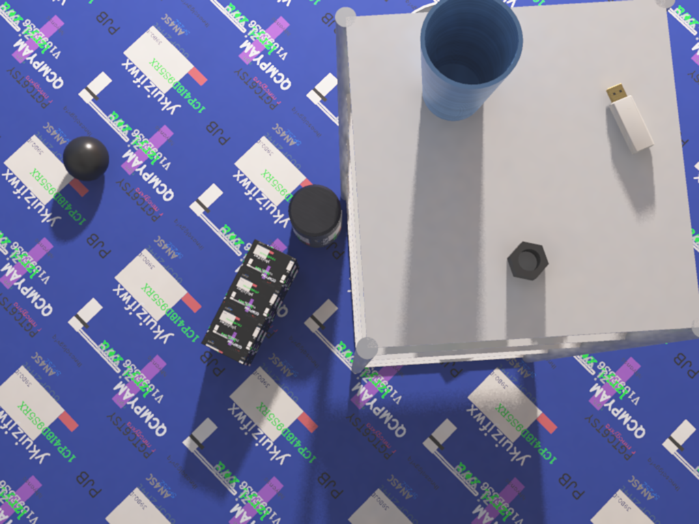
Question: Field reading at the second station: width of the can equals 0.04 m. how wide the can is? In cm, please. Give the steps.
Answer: True size = 4.0 cm (as stated)
Answer: 4.0 cm
